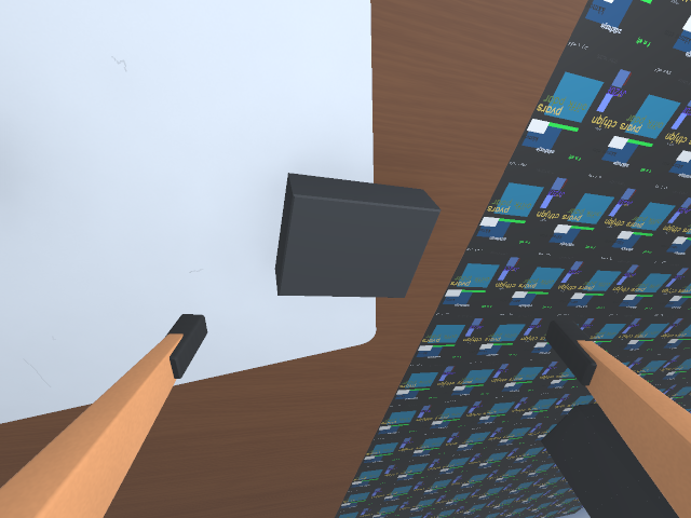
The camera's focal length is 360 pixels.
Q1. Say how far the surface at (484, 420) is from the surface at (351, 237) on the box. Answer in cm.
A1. Around 263 cm.

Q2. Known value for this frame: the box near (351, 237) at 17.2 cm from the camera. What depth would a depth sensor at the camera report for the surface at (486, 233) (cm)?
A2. 141.6 cm.

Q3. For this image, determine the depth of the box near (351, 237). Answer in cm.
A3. I'll go with the given 17.2 cm.

